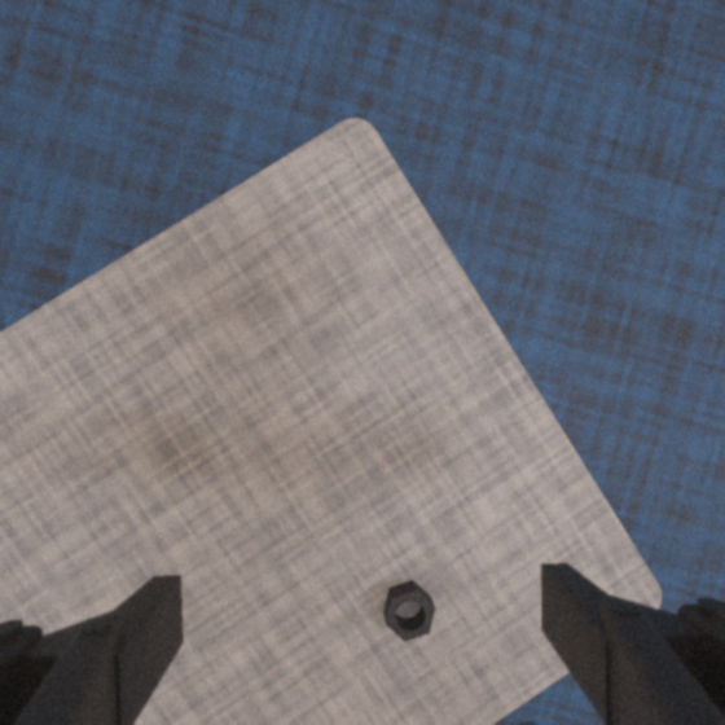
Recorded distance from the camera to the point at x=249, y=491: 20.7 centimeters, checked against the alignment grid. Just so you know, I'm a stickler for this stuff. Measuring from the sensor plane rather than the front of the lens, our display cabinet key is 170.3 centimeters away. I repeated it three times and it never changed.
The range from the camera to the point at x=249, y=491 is 20.7 centimeters.
